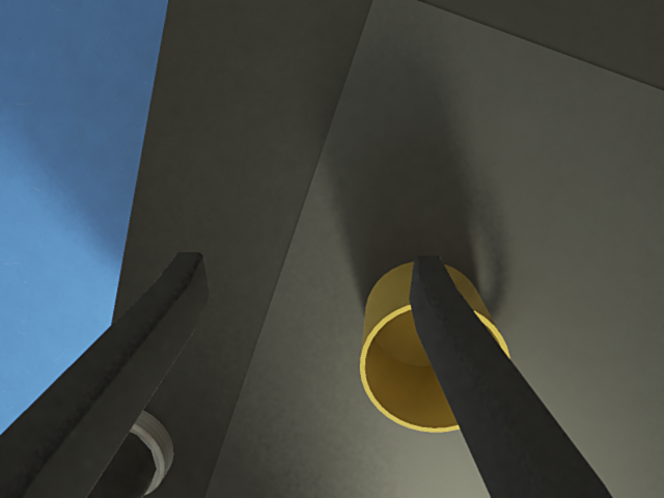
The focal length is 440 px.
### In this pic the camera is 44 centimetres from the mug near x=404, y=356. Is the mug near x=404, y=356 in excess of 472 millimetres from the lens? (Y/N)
N

